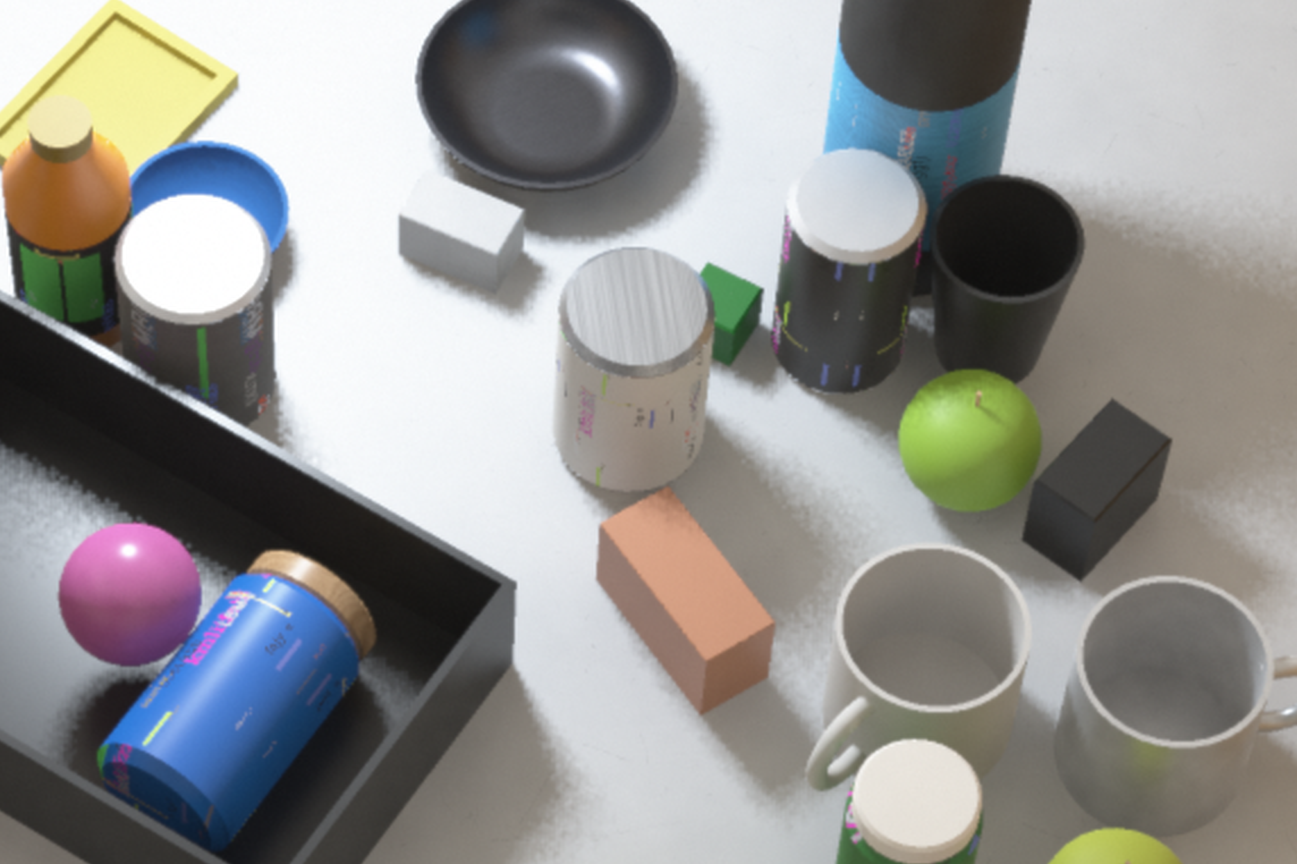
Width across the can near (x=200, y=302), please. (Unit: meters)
0.07

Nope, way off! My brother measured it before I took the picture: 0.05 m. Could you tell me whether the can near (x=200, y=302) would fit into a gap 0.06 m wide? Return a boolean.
True

